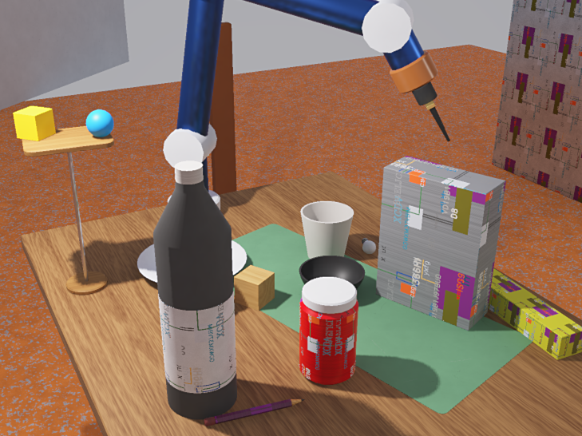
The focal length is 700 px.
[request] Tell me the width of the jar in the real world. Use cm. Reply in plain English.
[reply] Just about 7.1 cm.
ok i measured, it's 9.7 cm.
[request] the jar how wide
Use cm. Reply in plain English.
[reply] 9.7 cm
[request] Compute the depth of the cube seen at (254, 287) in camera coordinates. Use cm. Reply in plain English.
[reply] The camera is 143.3 cm from the cube seen at (254, 287).
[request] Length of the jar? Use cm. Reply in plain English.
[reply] 18.6 cm end to end.
